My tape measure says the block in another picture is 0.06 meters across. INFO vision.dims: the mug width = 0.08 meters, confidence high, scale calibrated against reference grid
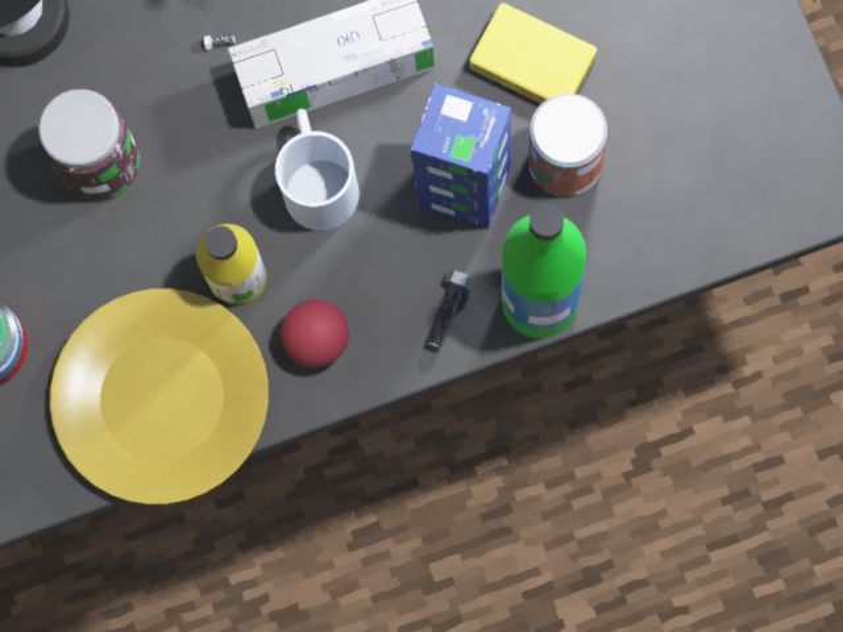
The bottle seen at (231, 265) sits 2.18 meters from the camera.
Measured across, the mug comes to 0.08 meters.
